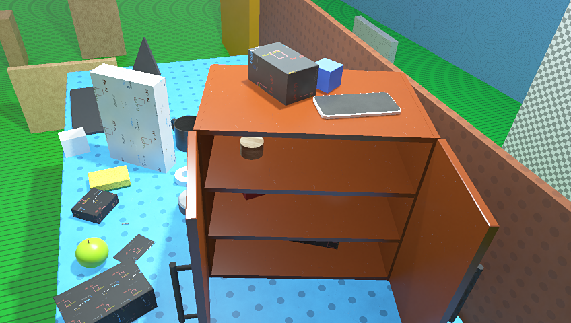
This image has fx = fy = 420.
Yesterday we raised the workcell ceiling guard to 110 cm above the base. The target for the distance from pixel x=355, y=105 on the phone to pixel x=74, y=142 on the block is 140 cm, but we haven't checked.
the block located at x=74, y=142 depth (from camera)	123 cm
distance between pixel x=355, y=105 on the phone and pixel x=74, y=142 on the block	88 cm
